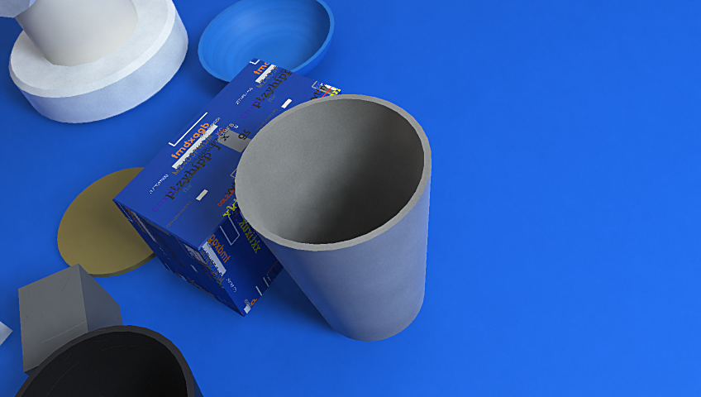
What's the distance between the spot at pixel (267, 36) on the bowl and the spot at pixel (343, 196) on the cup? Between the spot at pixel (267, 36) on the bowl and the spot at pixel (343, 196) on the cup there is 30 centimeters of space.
30 centimeters
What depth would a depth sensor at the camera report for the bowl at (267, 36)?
70.8 centimeters
